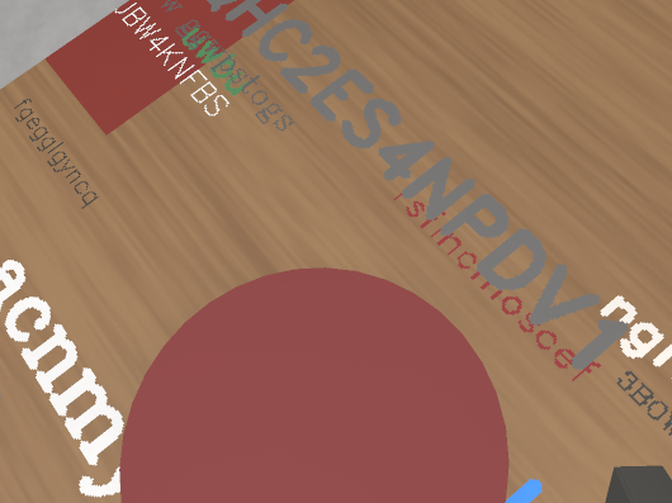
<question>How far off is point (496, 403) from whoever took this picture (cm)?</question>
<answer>18.3 cm</answer>
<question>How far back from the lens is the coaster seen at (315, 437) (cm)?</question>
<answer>18.5 cm</answer>
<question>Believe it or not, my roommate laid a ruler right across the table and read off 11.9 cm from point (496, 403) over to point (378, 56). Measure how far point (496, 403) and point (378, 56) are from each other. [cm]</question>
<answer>11.9 cm</answer>
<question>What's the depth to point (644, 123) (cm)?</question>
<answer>21.4 cm</answer>
